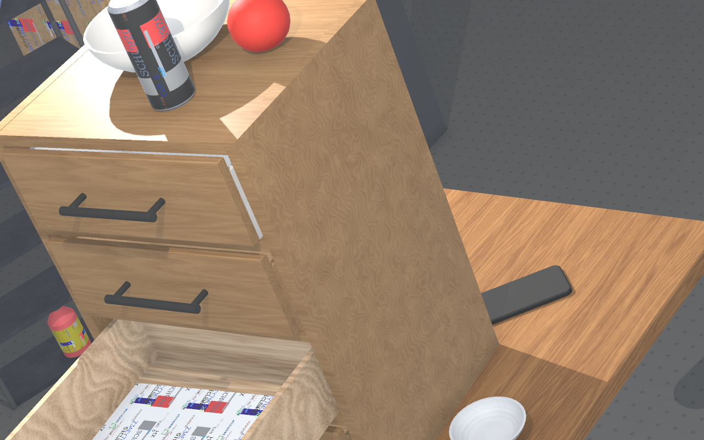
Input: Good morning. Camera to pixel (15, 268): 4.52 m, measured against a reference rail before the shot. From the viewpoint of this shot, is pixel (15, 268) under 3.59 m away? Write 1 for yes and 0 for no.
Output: 0
